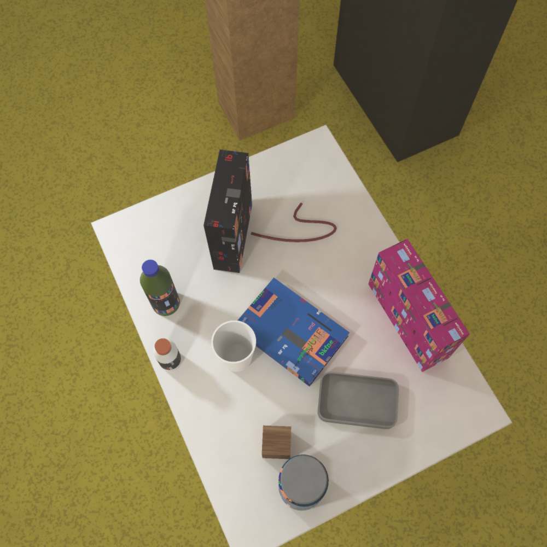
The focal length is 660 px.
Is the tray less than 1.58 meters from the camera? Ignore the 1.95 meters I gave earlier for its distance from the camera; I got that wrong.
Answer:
yes
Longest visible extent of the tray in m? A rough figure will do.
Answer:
0.16
